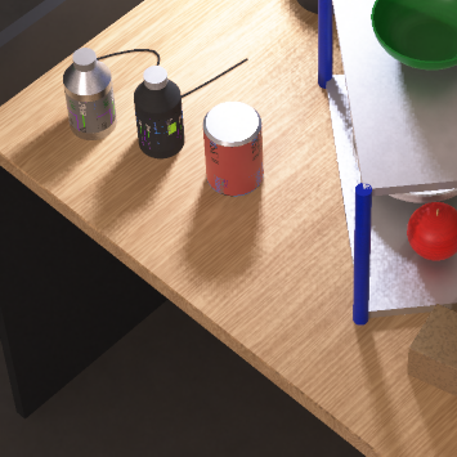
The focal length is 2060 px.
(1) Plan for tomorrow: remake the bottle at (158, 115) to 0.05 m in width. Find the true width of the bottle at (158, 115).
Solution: 0.06 m
